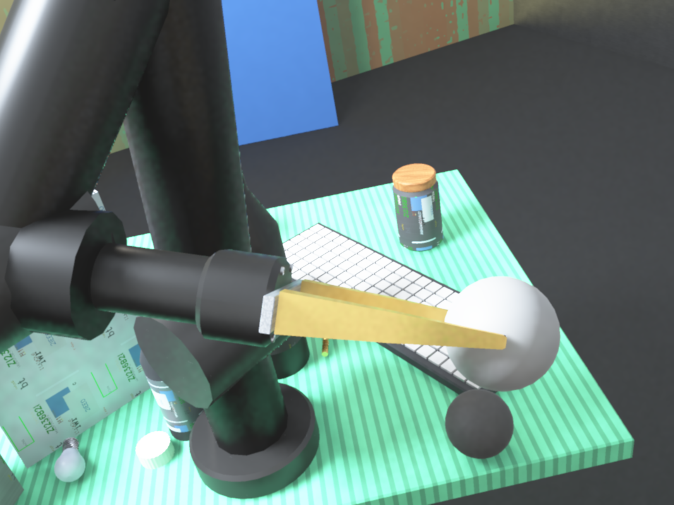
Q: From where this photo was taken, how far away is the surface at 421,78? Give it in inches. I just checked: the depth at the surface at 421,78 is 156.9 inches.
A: 156.9 inches
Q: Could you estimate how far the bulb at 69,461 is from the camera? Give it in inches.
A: About 32.2 inches
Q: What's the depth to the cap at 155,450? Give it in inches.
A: About 32.5 inches
